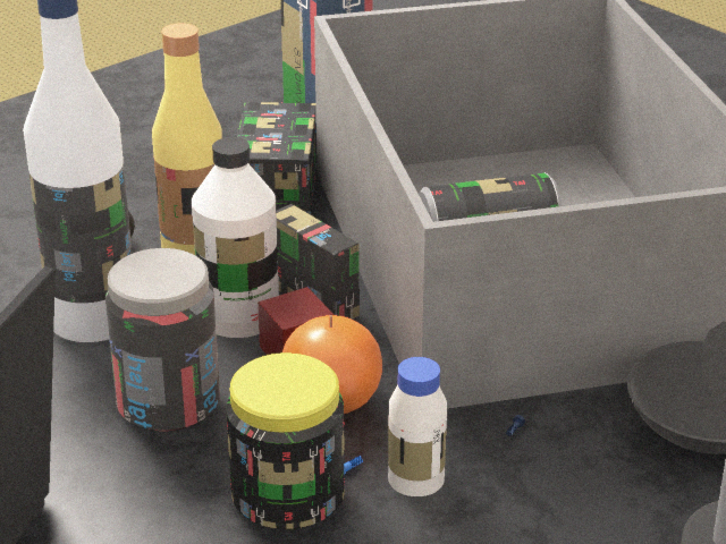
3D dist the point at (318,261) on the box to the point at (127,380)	21 cm.
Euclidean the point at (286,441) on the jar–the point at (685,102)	52.5 cm.
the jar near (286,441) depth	105.2 cm.
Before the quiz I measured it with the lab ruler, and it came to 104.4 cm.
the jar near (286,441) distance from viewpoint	104.4 cm.
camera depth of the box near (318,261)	128.7 cm.
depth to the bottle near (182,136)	128.8 cm.
